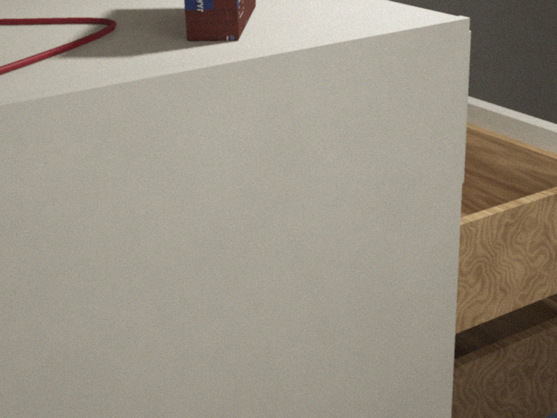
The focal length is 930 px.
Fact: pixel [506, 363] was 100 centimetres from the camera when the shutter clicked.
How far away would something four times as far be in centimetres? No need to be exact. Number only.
400

